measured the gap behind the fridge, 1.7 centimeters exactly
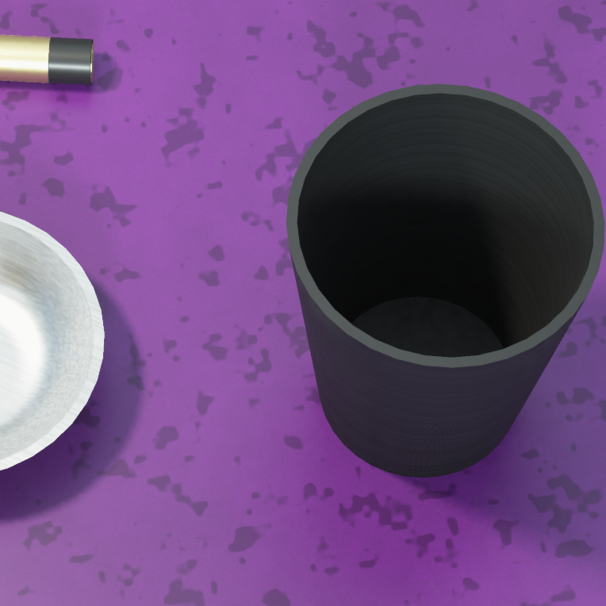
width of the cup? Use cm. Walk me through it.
Distance from the camera ≈ 90.0 cm
Endpoints: (290, 193), (556, 348)
Span in pixels = √((556 - 290)² + (348 - 193)²) = 308 px
Focal length ≈ 3290 px
True span = distance from the camera × span in pixels / focal length = 90.0 × 308 / 3290 = 8.4 cm
